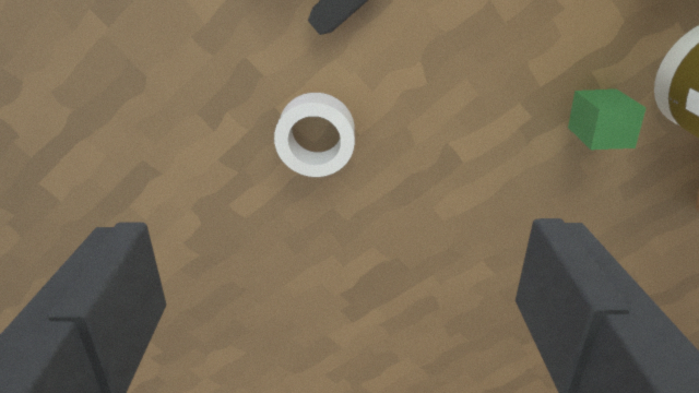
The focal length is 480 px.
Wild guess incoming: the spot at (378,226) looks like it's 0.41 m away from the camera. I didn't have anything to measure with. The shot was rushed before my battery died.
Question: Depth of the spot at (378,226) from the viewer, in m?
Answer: 0.34 m

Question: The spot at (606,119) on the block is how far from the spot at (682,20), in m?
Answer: 0.07 m

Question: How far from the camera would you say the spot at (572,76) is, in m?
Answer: 0.28 m

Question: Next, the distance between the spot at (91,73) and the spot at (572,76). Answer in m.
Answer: 0.29 m

